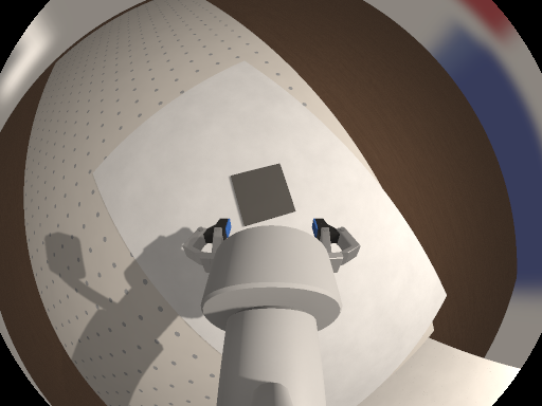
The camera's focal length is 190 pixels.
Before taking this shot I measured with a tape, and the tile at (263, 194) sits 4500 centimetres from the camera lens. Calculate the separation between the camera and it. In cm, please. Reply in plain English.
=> It looks closer to 23.6 centimetres, so I'd double-check that 4500 centimetres.
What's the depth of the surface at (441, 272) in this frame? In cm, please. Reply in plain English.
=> The surface at (441, 272) sits about 94.8 centimetres away.
